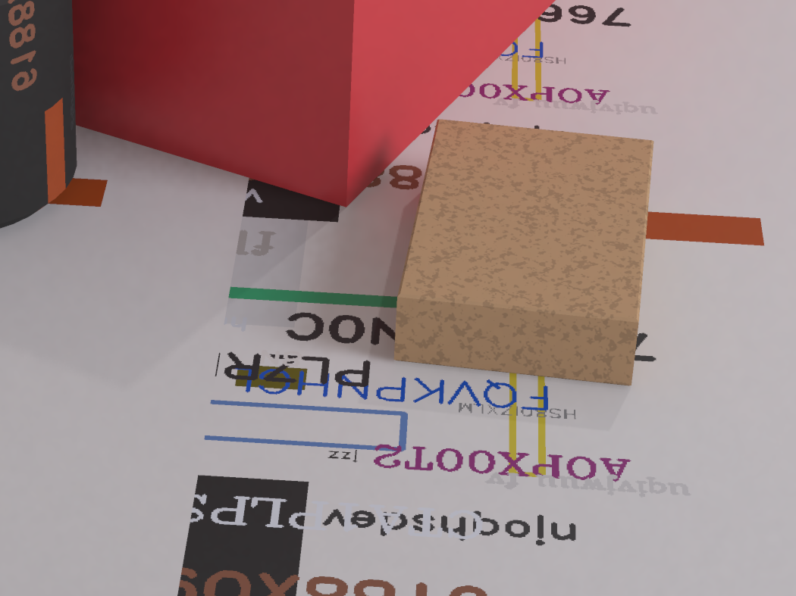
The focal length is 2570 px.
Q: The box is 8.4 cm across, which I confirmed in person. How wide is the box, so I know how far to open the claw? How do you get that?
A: True size = 8.4 cm (given)
Answer: 8.4 cm
